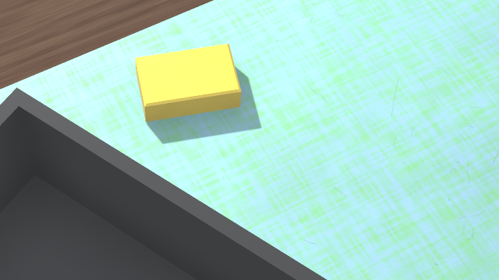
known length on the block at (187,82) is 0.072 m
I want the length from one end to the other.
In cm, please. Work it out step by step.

True span ≈ 7.2 cm, as given
Answer: 7.2 cm
